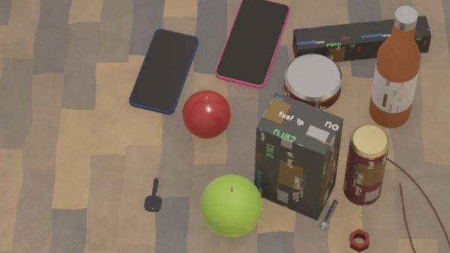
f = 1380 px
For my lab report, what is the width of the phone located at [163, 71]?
0.07 meters.
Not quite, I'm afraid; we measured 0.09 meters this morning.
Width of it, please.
0.09 meters.
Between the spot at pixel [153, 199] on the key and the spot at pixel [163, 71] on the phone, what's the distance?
0.28 meters.
